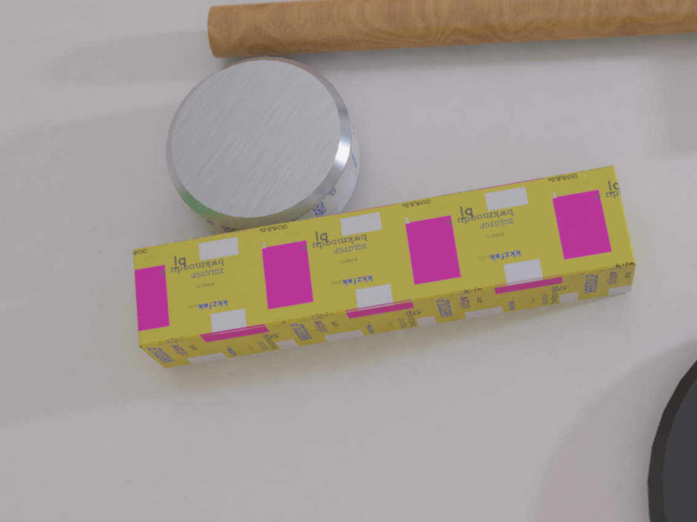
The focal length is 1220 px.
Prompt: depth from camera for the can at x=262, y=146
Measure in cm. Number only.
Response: 54.1

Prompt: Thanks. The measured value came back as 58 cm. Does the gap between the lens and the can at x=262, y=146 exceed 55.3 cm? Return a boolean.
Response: True

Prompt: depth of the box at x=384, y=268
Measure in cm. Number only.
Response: 54.6

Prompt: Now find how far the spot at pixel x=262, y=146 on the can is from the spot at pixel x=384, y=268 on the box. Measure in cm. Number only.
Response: 8.8

